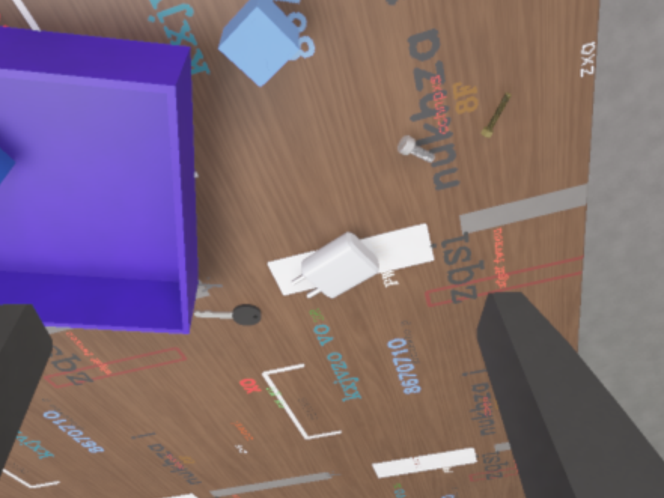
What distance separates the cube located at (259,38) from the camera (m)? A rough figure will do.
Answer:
approx. 0.24 m
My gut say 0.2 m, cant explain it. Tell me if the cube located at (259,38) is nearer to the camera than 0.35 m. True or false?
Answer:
true
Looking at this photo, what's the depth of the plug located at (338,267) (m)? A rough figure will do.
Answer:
approx. 0.37 m
